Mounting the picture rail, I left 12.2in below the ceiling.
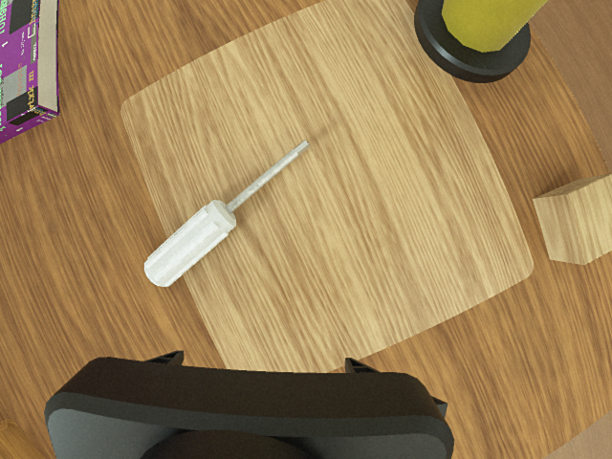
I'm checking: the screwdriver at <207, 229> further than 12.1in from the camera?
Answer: no
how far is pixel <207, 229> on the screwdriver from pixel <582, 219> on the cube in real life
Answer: 9.6in
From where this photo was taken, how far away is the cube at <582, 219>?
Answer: 8.1in
